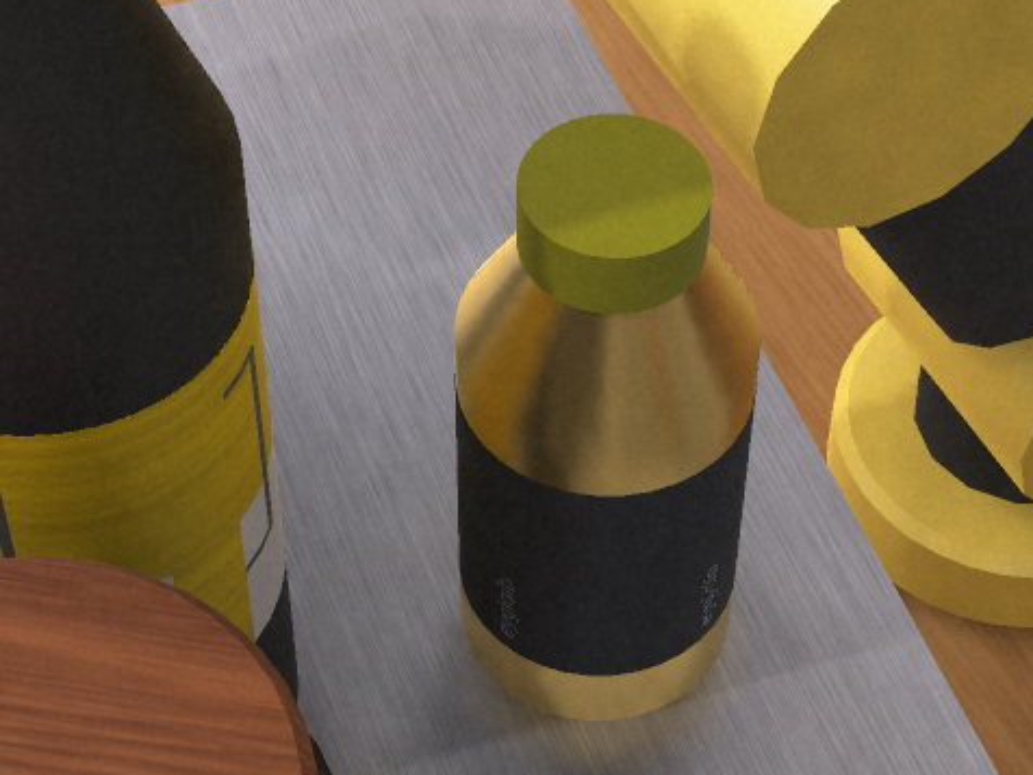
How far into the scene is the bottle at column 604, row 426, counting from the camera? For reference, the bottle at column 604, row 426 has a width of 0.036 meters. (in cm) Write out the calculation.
Real span ≈ 3.6 cm, as given
Edges: (456, 416), (751, 416)
Span in the image = 751 - 456 = 295 px
Focal length ≈ 2770 px
Distance from the camera = focal length * real span / span in the image = 2770 * 3.6 / 295 = 33.8 cm
